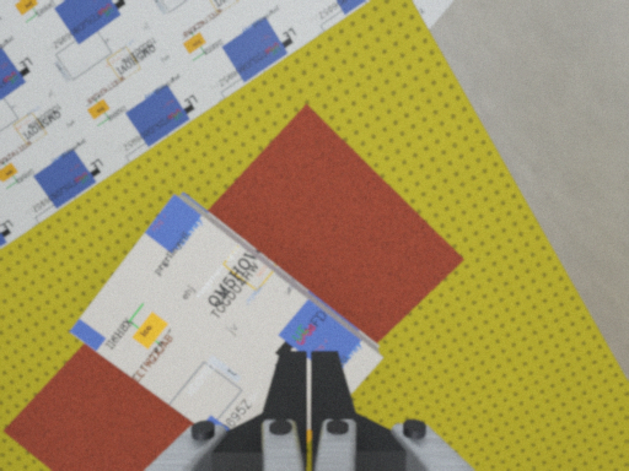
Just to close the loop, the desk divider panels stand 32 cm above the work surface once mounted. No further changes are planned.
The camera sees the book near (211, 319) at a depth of 44 cm.
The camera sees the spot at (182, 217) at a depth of 42 cm.
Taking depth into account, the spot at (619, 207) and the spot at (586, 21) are 30 cm apart.
